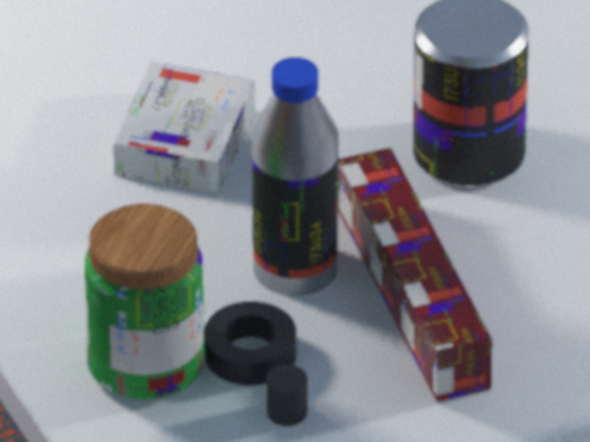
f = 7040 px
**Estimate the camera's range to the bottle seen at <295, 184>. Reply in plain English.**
The bottle seen at <295, 184> is at a depth of 14.5 ft.

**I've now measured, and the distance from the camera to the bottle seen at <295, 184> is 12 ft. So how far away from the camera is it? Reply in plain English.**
The bottle seen at <295, 184> sits 12 ft from the camera.

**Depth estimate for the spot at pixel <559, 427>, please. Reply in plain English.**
The spot at pixel <559, 427> sits 11.9 ft from the camera.

